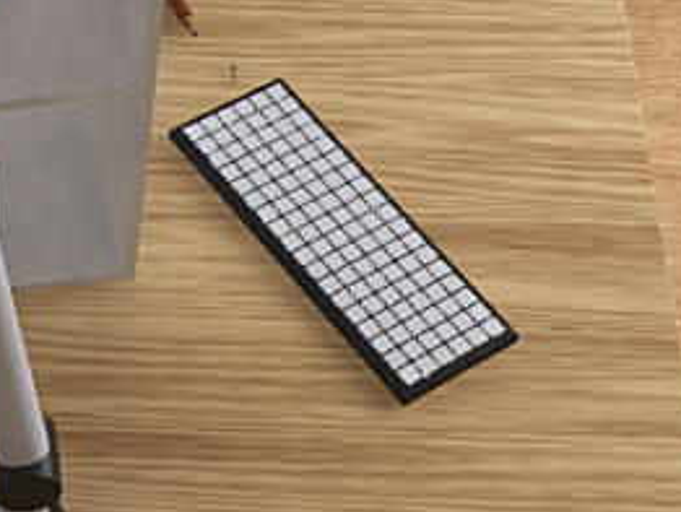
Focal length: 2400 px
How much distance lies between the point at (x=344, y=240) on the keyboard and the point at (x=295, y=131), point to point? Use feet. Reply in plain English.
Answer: My estimate is 0.4 feet.
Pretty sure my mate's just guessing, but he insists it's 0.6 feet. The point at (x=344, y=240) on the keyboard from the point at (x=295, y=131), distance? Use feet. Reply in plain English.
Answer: They're about 0.4 feet apart.
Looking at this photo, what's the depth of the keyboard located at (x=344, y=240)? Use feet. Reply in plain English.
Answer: The keyboard located at (x=344, y=240) sits about 7.1 feet away.
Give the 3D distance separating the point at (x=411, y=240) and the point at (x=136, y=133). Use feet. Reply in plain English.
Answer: Somewhere around 1.1 feet.
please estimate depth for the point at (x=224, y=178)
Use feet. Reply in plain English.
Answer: 7.2 feet.
